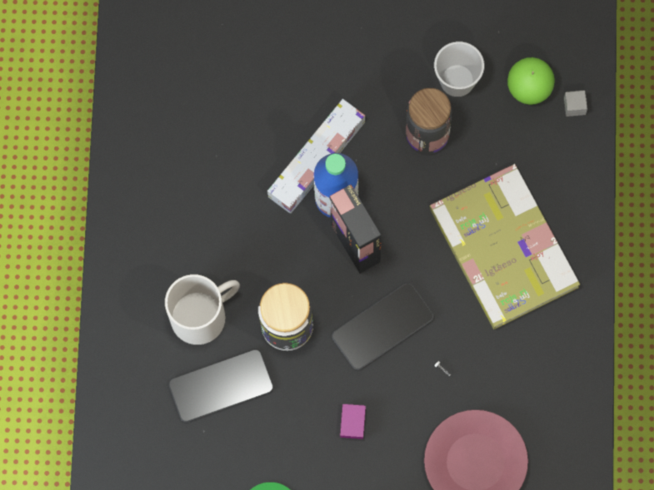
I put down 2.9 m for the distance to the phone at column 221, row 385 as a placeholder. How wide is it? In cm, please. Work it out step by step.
Depth ~ 383.8 cm
Opposite edges: (213, 363), (229, 408)
Size in pixels = sqrt((229 - 213)**2 + (408 - 363)**2) = 48 px
Focal length ~ 2420 px
Actual size = depth * size in pixels / focal length = 383.8 * 48 / 2420 = 7.6 cm
